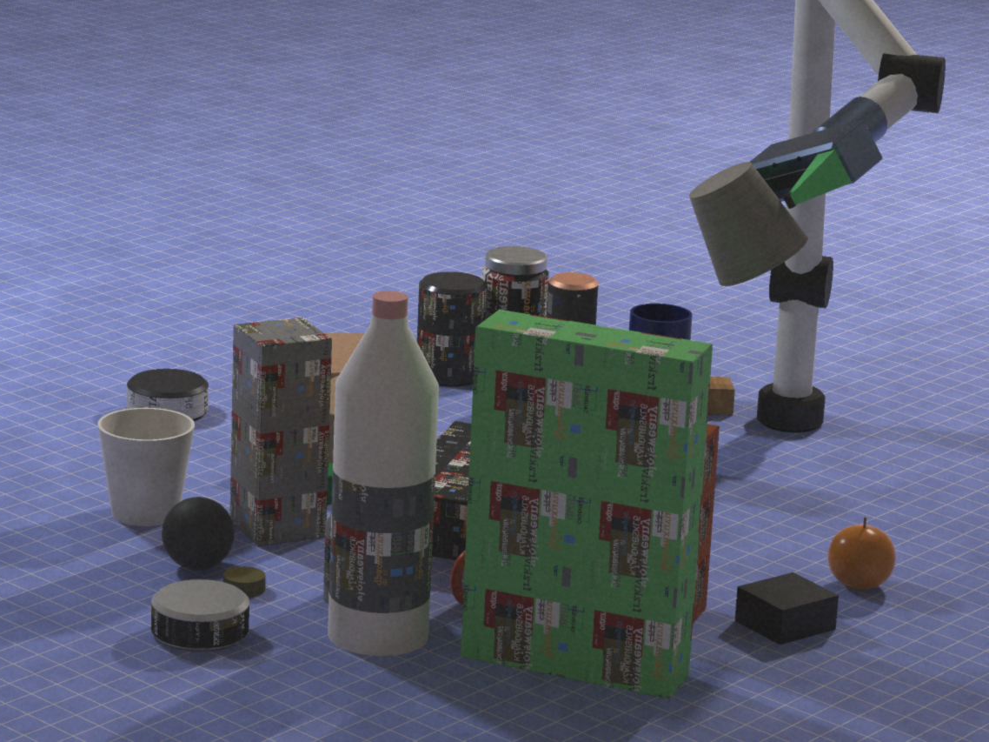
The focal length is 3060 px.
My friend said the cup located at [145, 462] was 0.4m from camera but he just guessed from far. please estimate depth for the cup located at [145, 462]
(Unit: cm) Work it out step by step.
Real size ≈ 7.7 cm
Edges: (104, 467), (186, 467)
Size in pixels = 186 - 104 = 82 px
Distance from the camera = focal length × real size / size in pixels = 3060 × 7.7 / 82 = 287.3 cm
